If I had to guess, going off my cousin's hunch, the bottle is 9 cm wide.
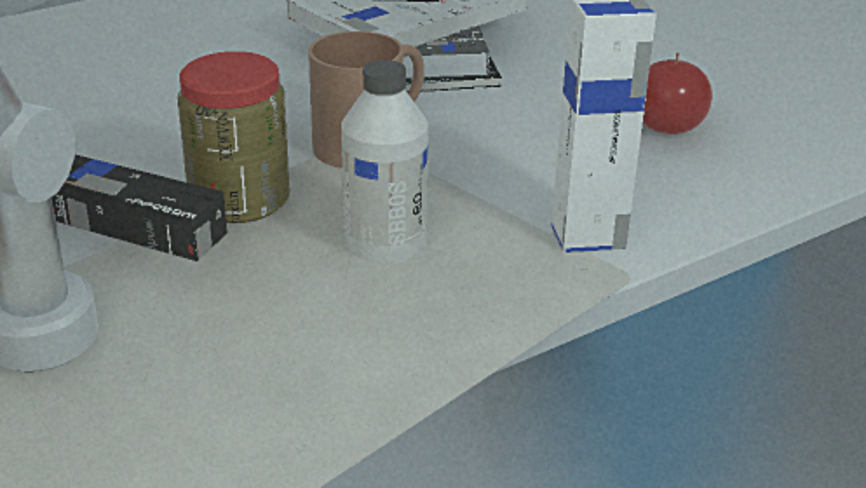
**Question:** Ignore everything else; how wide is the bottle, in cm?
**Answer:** roughly 6 cm

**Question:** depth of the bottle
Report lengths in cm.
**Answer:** Roughly 77 cm.

